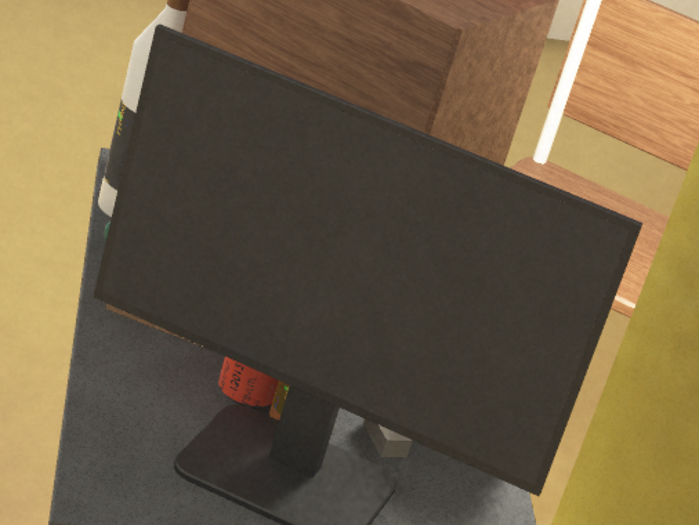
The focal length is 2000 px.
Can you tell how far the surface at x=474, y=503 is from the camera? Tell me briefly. Roughly 2.27 m from the viewpoint.
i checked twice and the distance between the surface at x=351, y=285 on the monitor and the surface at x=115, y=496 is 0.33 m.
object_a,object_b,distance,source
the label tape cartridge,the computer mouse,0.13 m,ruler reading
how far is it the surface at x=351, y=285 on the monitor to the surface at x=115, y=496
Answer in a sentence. I get 0.33 m.
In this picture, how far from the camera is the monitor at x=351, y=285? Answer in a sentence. That's 2.06 m.
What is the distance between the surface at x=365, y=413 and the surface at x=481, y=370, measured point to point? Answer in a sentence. It comes to 0.15 m.
